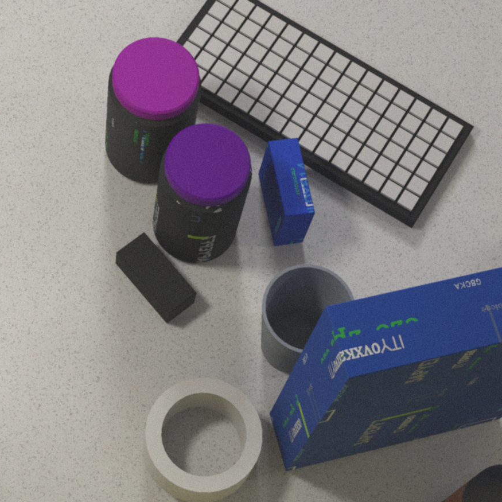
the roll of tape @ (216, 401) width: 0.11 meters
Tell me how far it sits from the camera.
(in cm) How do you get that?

True size = 11.0 cm (your figure)
Edges: (145, 429), (259, 452)
Apparent size = √((259 - 145)² + (452 - 429)²) = 116 px
Focal length ≈ 1350 px
Depth = focal length × true size / apparent size = 1350 × 11.0 / 116 = 128.0 cm
